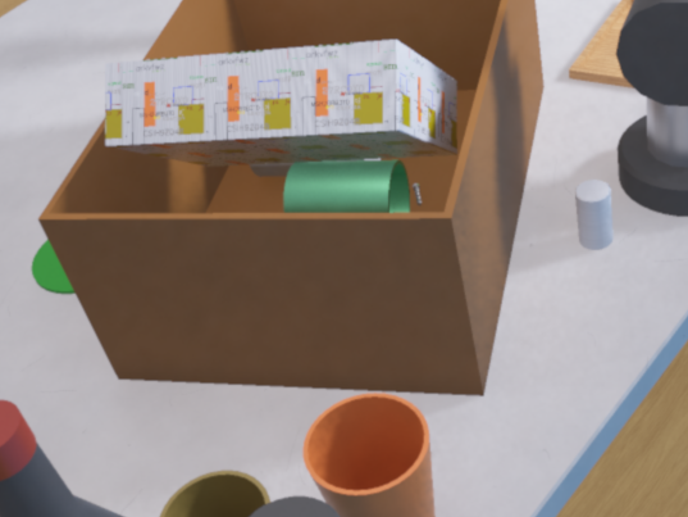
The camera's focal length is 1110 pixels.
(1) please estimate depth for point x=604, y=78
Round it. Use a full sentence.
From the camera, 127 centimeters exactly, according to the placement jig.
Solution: The depth of point x=604, y=78 is 127 centimeters.
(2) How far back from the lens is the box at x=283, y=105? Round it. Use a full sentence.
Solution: In camera coordinates, the box at x=283, y=105 has a depth of 90 centimeters.
